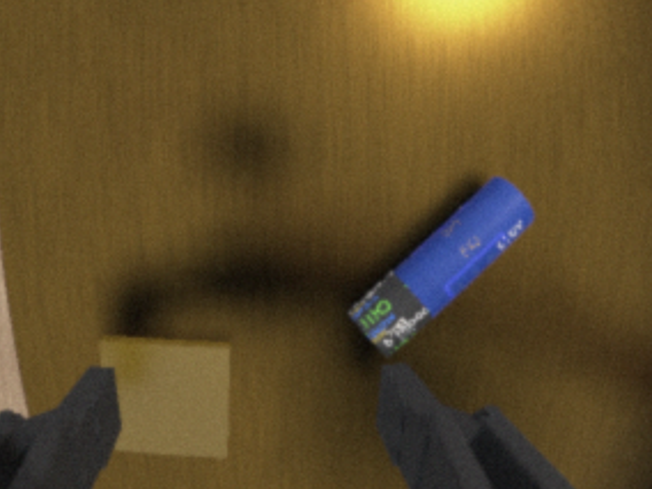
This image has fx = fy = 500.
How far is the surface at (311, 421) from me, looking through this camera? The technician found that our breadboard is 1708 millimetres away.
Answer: 184 millimetres
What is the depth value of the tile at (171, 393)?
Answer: 168 millimetres
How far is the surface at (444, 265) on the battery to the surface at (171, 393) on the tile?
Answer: 105 millimetres
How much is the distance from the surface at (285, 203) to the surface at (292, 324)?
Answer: 43 millimetres
